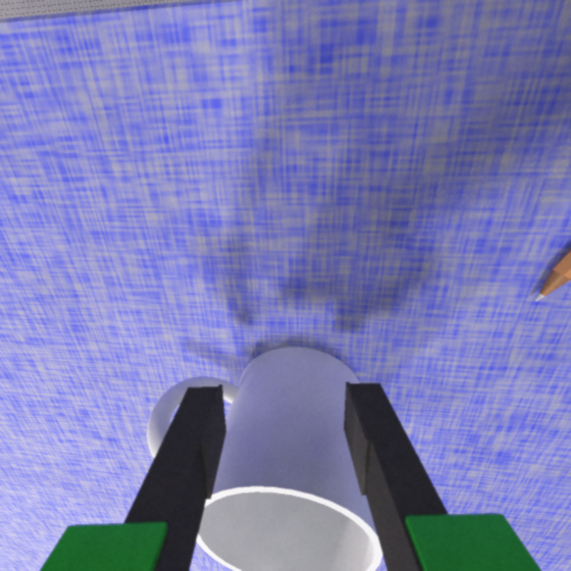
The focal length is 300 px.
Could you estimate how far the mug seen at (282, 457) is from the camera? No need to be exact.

Approximately 12 cm.

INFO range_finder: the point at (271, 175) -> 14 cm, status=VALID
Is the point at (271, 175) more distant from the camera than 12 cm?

Yes.

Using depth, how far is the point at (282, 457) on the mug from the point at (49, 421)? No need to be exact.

Approximately 24 cm.

